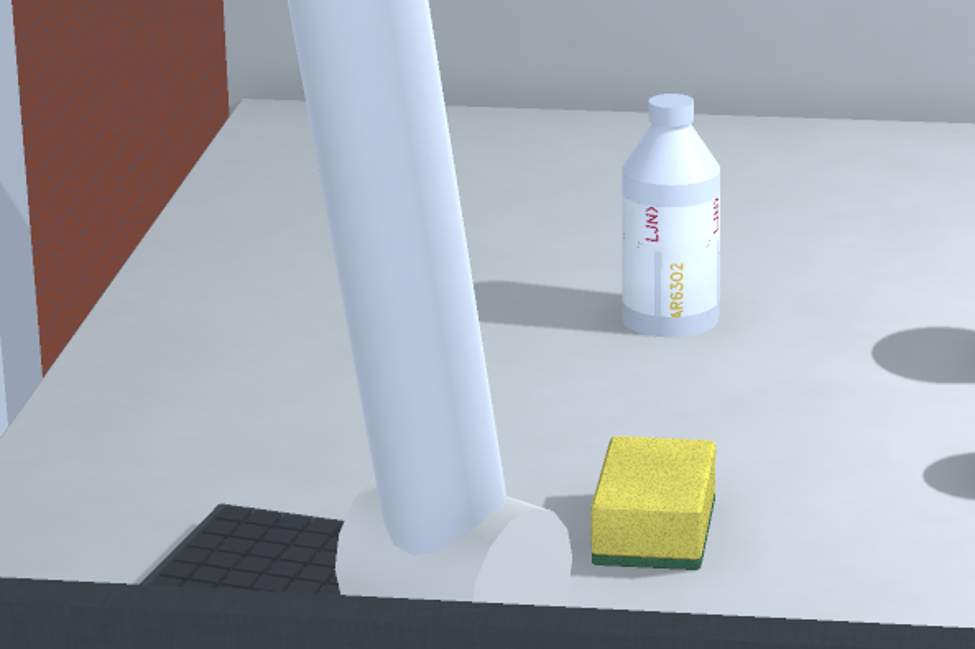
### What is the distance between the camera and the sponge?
roughly 181 centimetres

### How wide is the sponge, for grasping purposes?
roughly 7 centimetres

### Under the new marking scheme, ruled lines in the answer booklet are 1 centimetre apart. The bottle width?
roughly 6 centimetres

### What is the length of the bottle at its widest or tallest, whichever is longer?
roughly 16 centimetres

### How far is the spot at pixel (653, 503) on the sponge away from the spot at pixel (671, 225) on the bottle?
roughly 34 centimetres

